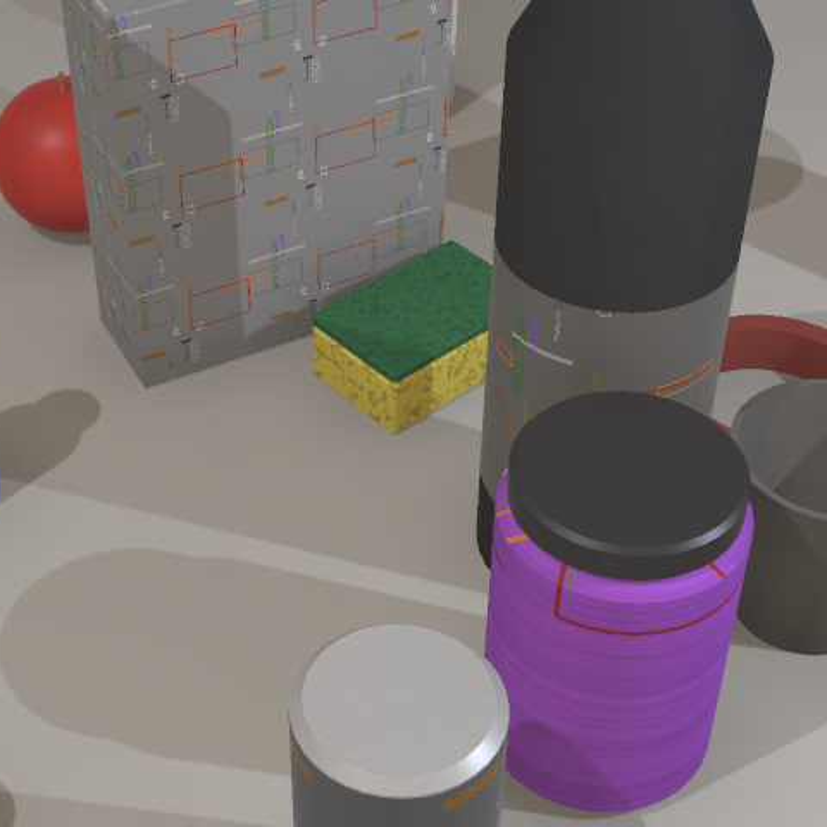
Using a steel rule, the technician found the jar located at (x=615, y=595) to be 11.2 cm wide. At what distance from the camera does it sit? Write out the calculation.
Actual size ≈ 11.2 cm (from the question)
Edge pixels: (489, 575), (732, 626)
Size in the image = √((732 - 489)² + (626 - 575)²) = 248 px
Focal length ≈ 1750 px
Distance from the camera = focal length · actual size / size in the image = 1750 · 11.2 / 248 = 79.0 cm
